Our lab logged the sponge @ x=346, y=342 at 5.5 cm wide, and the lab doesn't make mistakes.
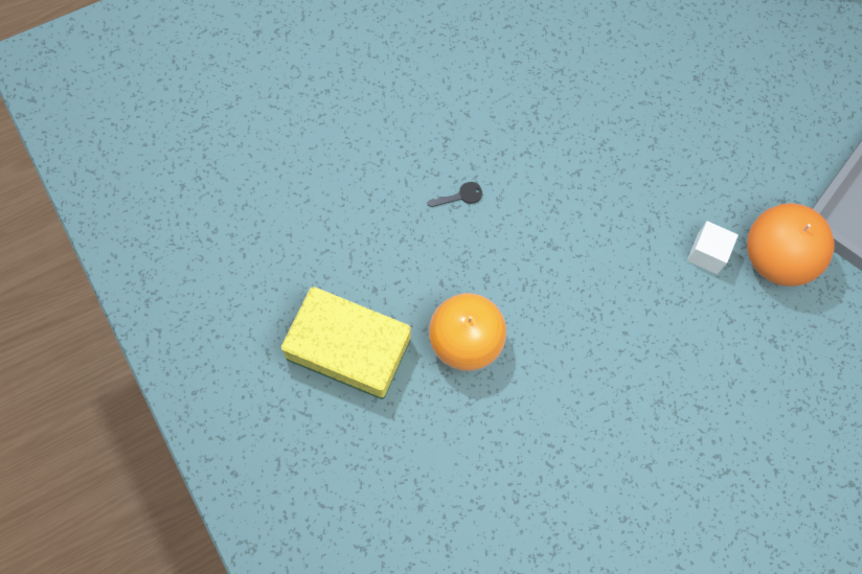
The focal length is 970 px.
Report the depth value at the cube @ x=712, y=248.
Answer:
Relative to the camera, the cube @ x=712, y=248 sits at a depth of 75.6 cm.
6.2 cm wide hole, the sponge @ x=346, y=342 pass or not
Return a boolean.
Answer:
True
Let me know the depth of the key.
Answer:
Seen from the camera, the key lies at a depth of 78.3 cm.
